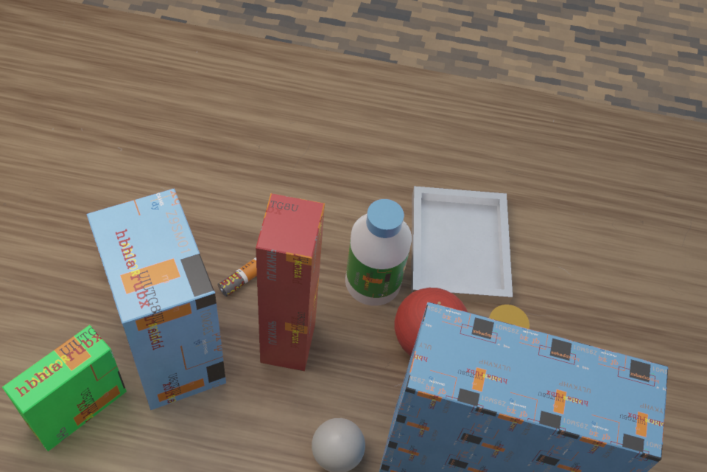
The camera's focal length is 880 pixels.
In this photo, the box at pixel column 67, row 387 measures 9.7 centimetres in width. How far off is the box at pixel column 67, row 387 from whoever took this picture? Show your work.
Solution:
Physical size ≈ 9.7 cm (your figure)
Edges: (23, 420), (113, 356)
Apparent size = √((113 − 23)² + (420 − 356)²) = 110 px
Depth = focal length × physical size ÷ apparent size = 880 × 9.7 ÷ 110 = 77.6 cm
